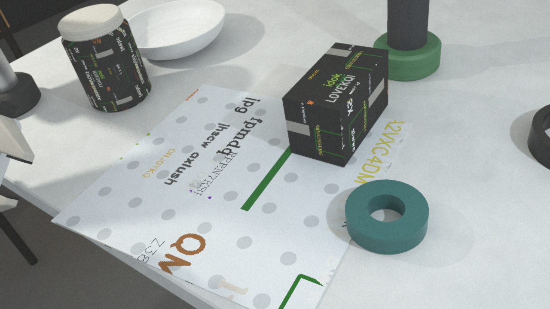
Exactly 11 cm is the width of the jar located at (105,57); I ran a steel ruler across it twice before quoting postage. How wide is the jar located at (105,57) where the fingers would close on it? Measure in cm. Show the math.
True size: about 11.0 cm, as given
So the width is 11.0 cm.
